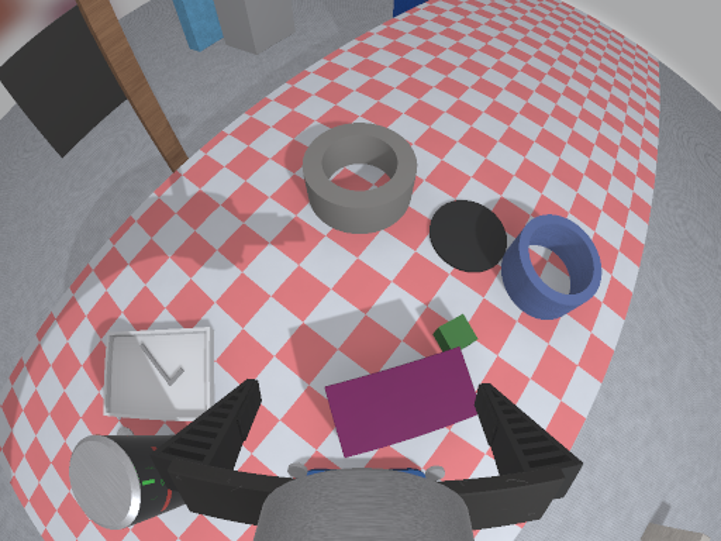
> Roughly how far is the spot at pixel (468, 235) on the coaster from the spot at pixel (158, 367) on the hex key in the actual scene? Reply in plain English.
Measured in 3D, the distance from the spot at pixel (468, 235) on the coaster to the spot at pixel (158, 367) on the hex key is 34.2 centimeters.
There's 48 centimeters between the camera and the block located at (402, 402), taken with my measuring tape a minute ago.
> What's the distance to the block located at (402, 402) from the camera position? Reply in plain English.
Relative to the camera, the block located at (402, 402) sits at a depth of 48 centimeters.
